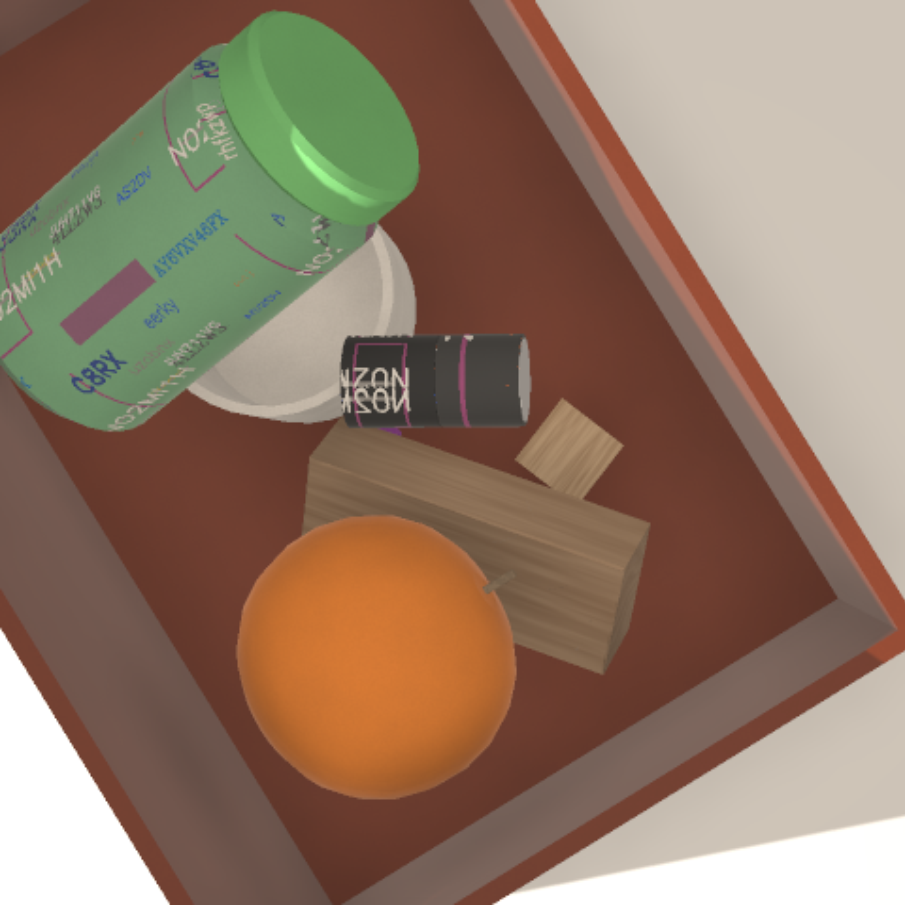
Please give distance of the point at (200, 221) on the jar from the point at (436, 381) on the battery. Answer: 9.1 centimeters
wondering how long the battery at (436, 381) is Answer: 5.2 centimeters
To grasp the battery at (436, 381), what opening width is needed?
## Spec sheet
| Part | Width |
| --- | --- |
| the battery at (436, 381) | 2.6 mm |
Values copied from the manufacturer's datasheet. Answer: About 2.6 centimeters, going by the photo. Is 2.6 mm a typo?
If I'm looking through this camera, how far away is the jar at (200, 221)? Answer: 63.7 centimeters
